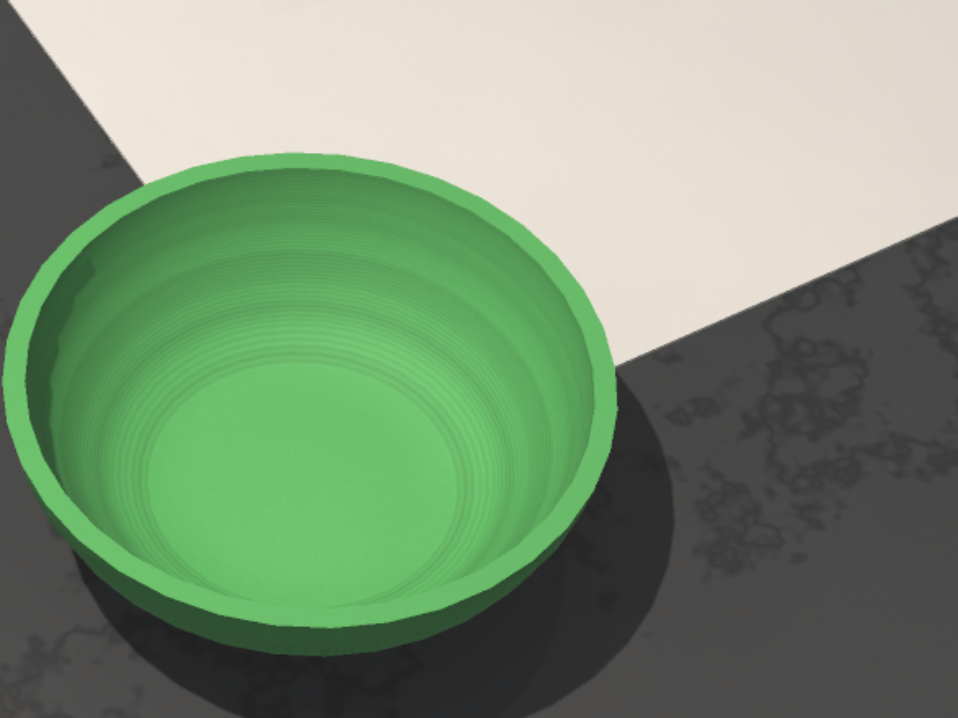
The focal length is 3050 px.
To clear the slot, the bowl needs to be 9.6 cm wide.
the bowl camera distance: 43.5 cm
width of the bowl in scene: 8.1 cm
